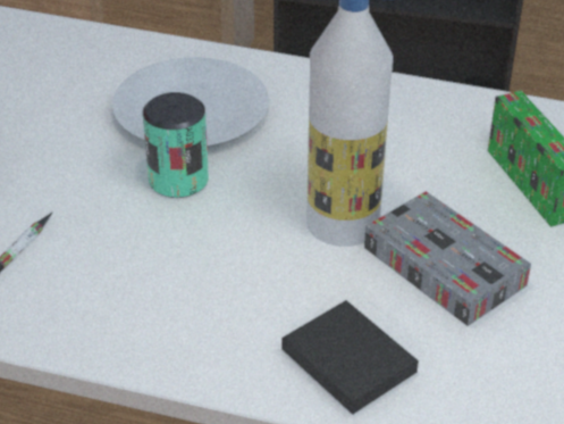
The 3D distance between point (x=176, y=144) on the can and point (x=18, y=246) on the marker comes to 213 millimetres.
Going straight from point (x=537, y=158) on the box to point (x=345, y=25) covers 324 millimetres.
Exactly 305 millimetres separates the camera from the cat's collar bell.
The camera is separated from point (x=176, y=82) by 1590 millimetres.
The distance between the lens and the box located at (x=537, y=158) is 1364 millimetres.
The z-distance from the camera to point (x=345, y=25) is 1185 millimetres.
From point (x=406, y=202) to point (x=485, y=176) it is 149 millimetres.
